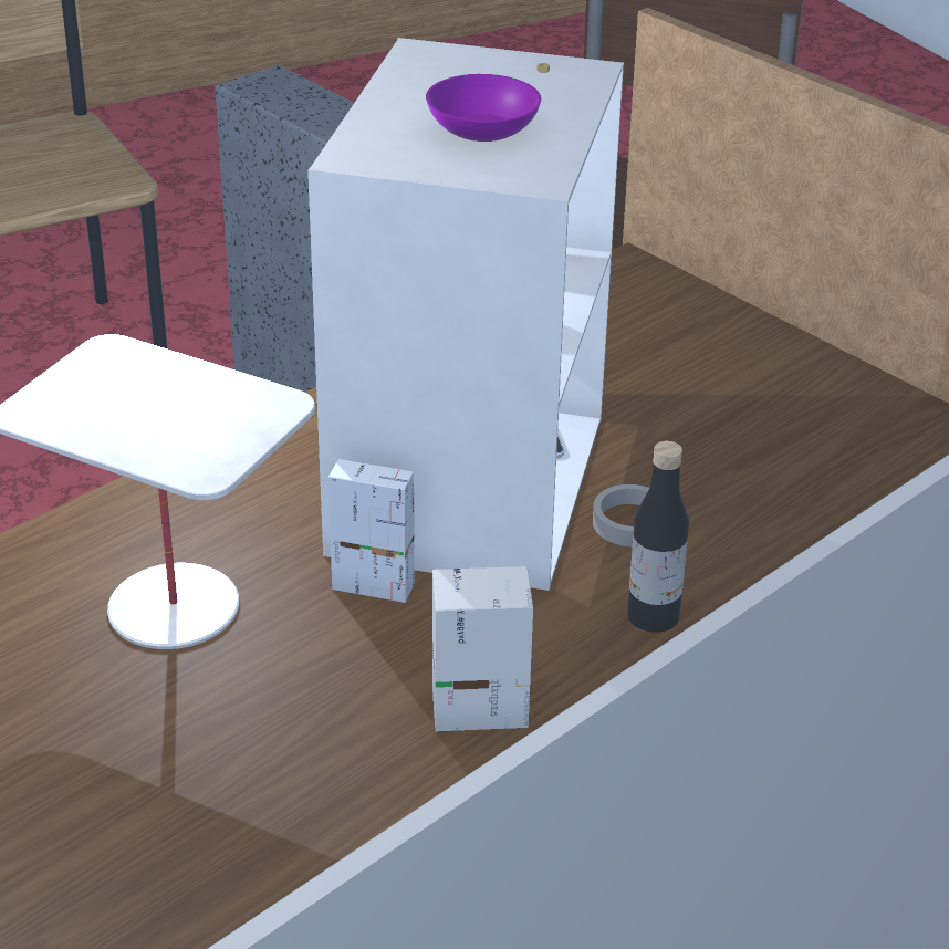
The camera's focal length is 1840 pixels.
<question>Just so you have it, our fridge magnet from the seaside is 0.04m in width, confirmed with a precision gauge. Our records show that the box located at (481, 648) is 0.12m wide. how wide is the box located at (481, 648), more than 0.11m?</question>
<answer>yes</answer>
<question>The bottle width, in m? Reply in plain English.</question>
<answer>0.07m wide.</answer>
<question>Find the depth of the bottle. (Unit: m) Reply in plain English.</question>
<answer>Depth: 2.4m.</answer>
